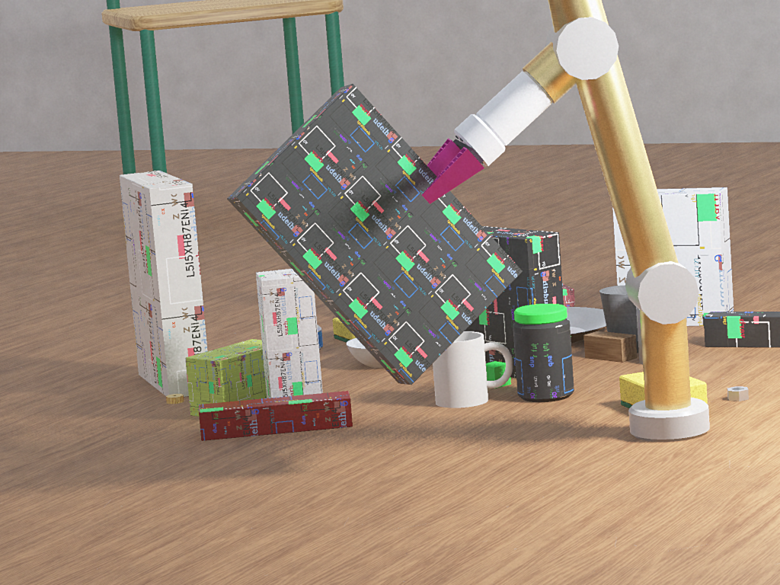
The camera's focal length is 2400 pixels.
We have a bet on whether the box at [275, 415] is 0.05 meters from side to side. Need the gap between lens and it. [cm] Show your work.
Actual size: about 4.6 cm
Endpoints: (273, 398), (277, 433)
Size in the image = sqrt((277 - 273)^2 + (433 - 398)^2) = 35 px
Distance = focal length * actual size / size in the image = 2400 * 4.6 / 35 = 315.4 cm
